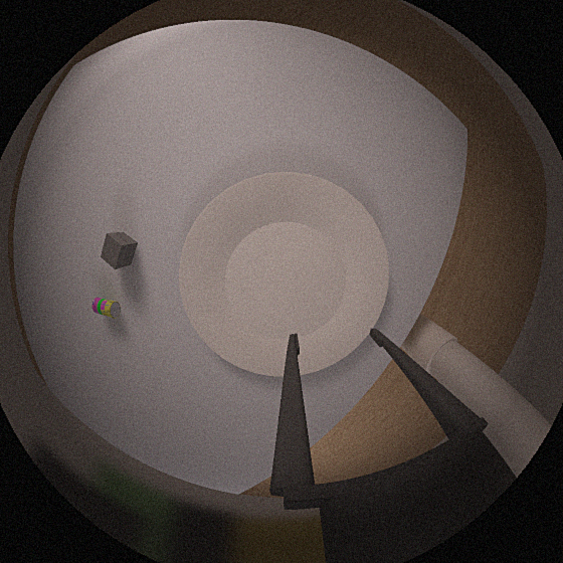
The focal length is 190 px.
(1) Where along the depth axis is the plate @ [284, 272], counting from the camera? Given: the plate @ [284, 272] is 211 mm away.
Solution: 211 mm.
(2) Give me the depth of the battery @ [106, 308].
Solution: 193 mm.
